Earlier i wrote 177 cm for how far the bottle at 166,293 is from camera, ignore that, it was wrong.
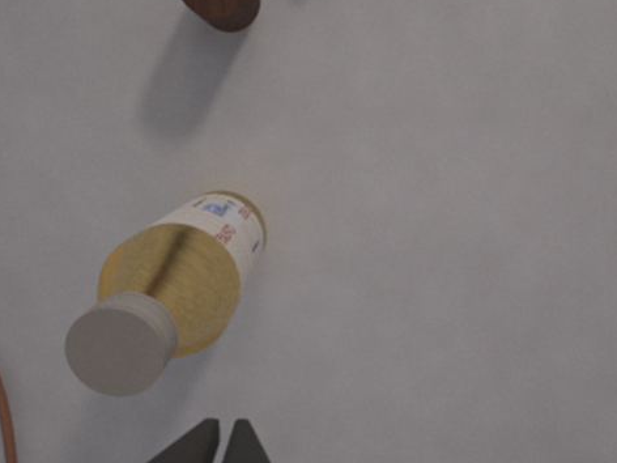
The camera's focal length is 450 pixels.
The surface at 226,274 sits 18 cm from the camera.
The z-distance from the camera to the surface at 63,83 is 26 cm.
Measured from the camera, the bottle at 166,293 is 15 cm away.
